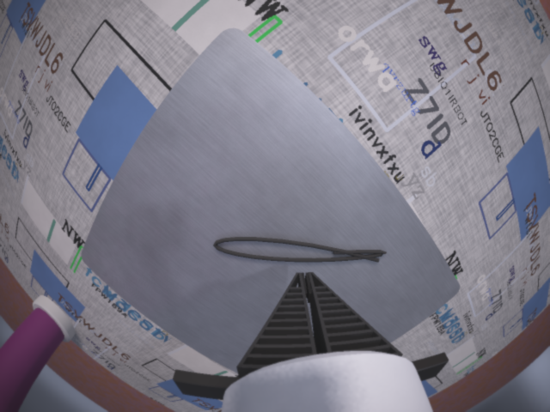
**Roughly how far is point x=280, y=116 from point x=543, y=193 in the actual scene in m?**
0.31

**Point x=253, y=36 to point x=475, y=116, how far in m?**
0.18

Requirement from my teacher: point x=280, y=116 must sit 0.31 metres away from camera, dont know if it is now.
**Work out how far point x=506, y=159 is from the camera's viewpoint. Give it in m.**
0.15

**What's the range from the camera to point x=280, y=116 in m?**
0.15

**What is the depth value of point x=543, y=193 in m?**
0.15

